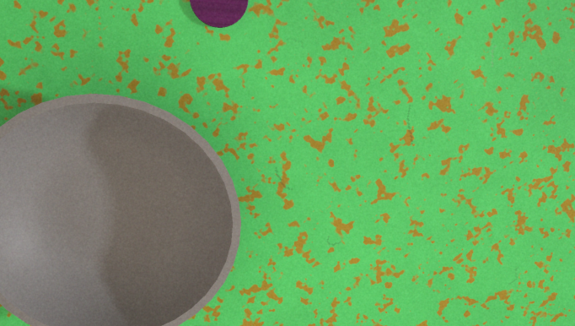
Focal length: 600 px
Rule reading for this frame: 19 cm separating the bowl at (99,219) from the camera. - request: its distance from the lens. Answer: The bowl at (99,219) has a depth from the camera of 19 cm.
